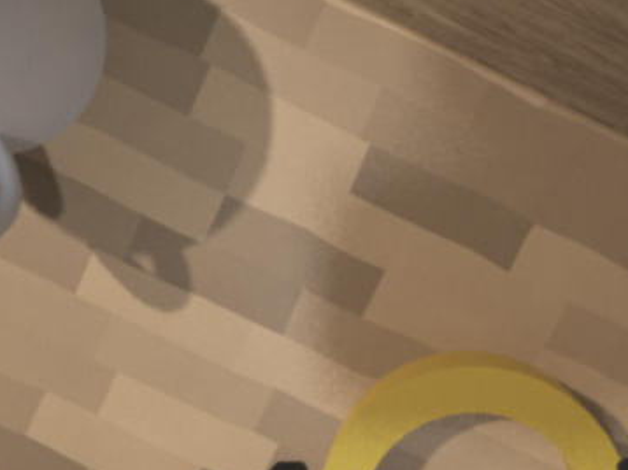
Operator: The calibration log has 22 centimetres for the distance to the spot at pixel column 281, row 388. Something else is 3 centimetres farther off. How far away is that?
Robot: 25 centimetres.
